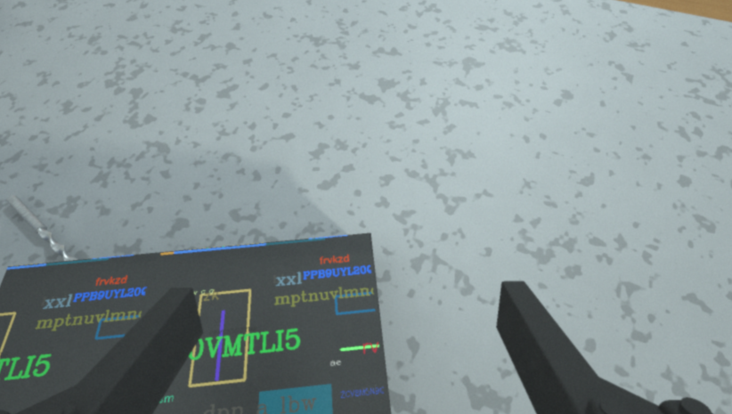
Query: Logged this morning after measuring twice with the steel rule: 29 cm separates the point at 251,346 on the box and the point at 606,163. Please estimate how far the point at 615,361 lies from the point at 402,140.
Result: I get 20.9 cm.
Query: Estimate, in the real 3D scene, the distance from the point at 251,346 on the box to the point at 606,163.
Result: 29 cm
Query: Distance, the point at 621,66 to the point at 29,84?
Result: It comes to 55.1 cm.
